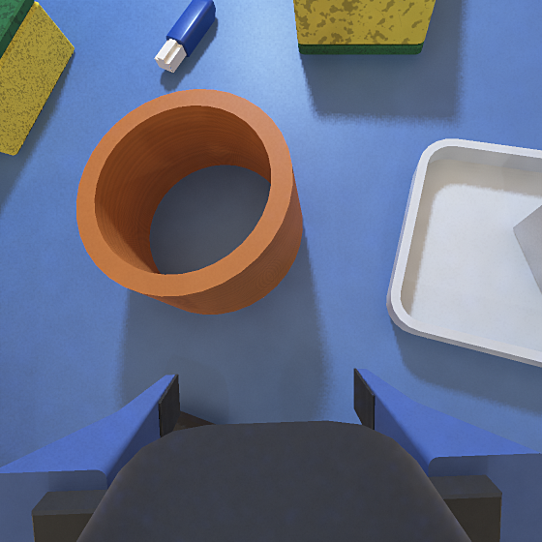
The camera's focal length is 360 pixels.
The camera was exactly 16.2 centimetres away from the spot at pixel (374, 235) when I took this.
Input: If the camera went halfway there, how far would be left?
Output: 8.1 centimetres
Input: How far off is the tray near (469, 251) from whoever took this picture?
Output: 15.1 centimetres
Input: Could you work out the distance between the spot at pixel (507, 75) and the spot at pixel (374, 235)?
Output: 10.2 centimetres
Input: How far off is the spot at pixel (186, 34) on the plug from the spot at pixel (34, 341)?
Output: 17.9 centimetres
